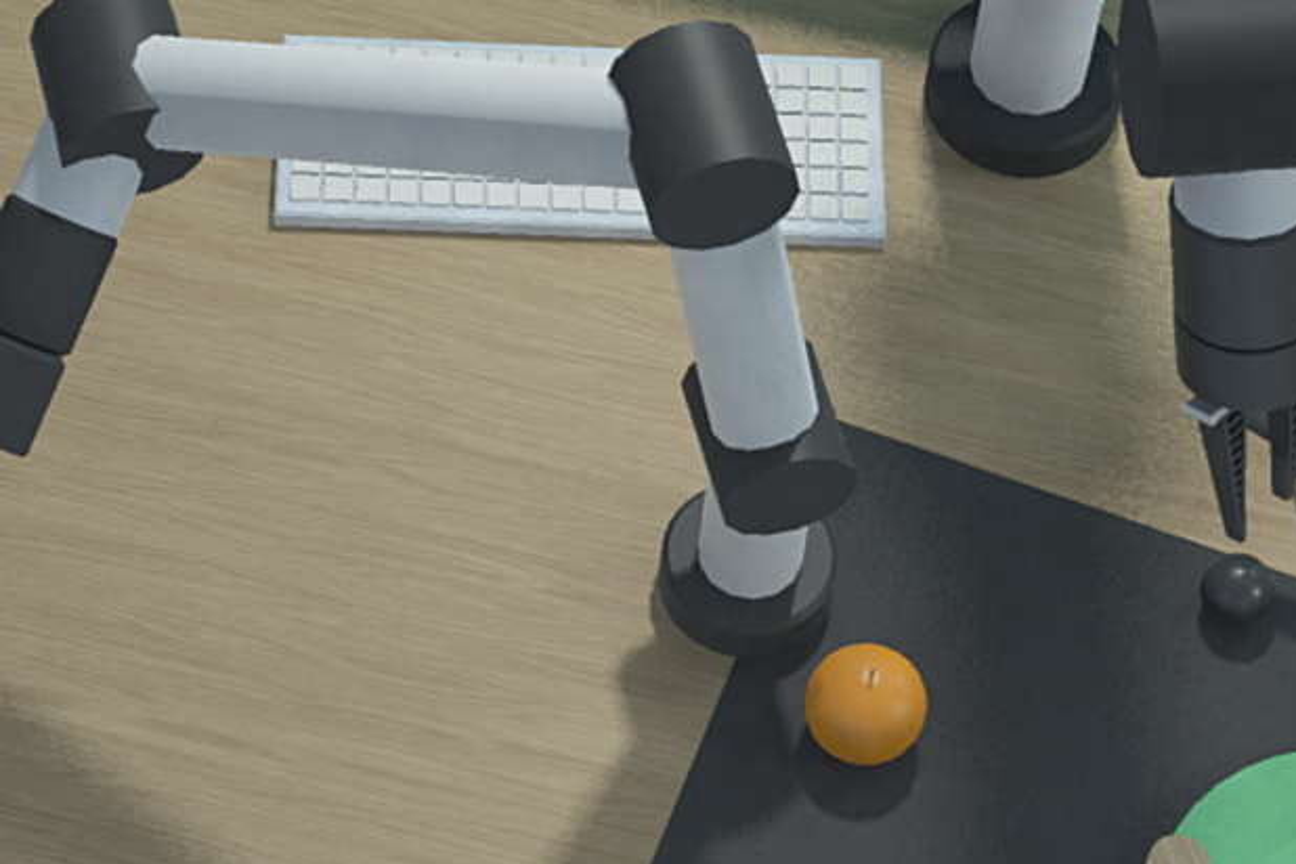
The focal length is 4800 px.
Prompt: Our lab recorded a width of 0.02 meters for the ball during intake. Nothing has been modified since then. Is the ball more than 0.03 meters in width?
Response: No

